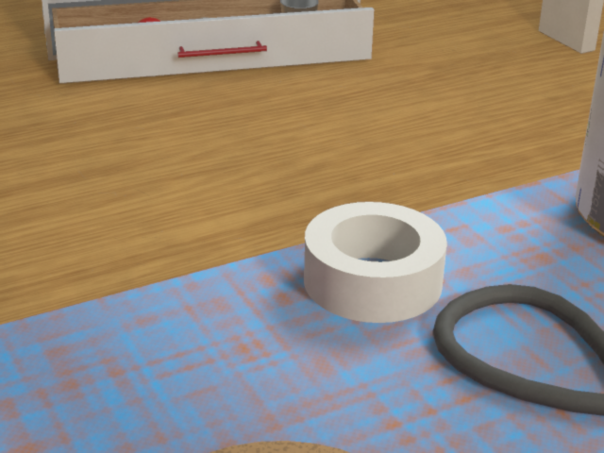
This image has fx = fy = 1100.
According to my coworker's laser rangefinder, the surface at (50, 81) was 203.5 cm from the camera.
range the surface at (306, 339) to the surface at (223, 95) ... 165.5 cm
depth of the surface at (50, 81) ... 203.5 cm
